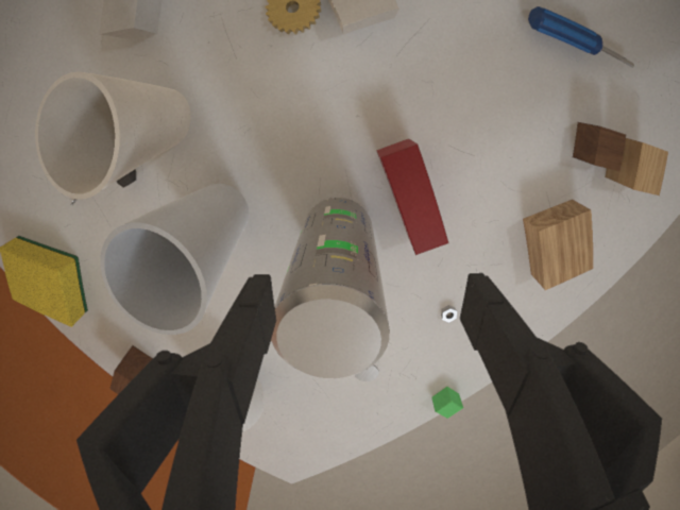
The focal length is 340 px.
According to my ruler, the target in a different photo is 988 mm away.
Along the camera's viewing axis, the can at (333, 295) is 131 mm out.
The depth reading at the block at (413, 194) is 212 mm.
